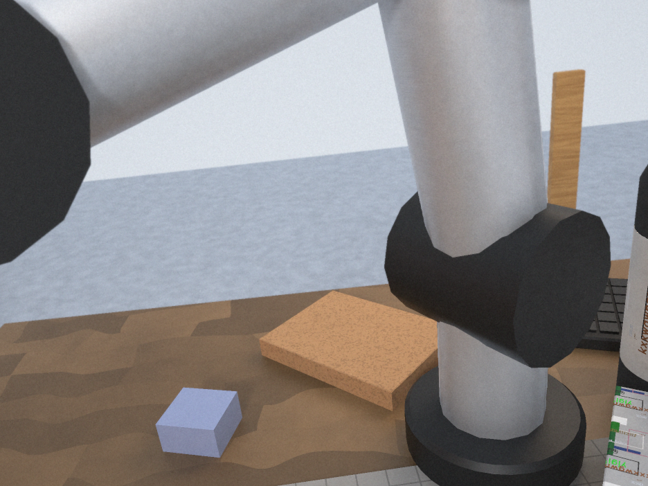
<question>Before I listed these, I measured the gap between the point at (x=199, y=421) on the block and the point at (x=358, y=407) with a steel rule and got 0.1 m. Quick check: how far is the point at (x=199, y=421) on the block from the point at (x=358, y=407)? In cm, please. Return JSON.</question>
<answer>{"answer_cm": 10}</answer>
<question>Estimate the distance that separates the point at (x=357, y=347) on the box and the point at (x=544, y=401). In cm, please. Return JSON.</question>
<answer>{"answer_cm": 13.9}</answer>
